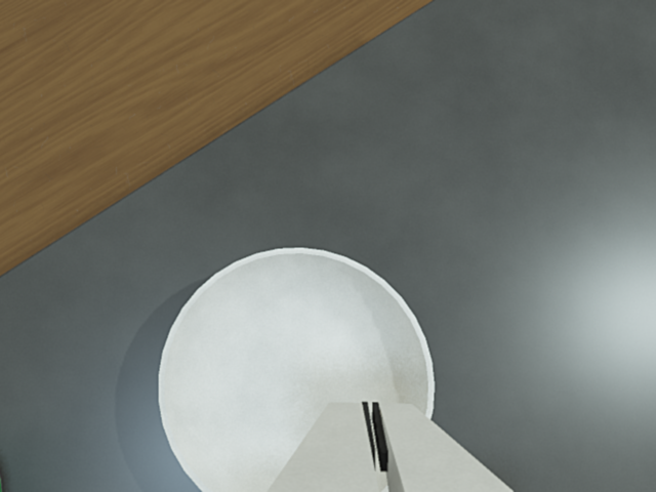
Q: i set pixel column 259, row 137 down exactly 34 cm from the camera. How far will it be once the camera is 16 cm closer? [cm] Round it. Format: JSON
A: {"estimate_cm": 18}
